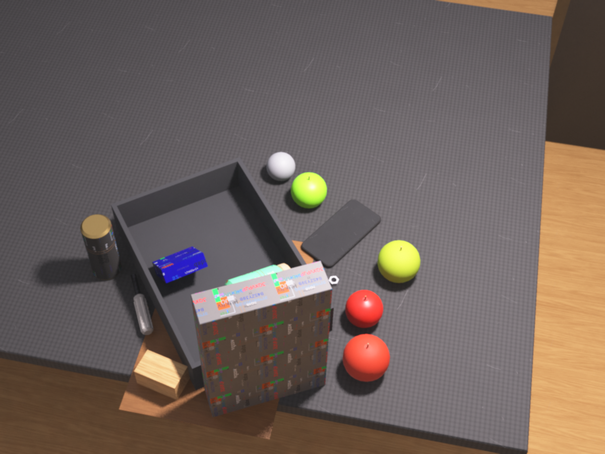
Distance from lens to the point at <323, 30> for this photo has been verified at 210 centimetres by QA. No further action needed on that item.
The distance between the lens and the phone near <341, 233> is 174 centimetres.
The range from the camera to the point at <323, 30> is 210 centimetres.
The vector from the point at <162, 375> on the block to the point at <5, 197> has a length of 53 centimetres.
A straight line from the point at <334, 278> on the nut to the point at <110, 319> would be 40 centimetres long.
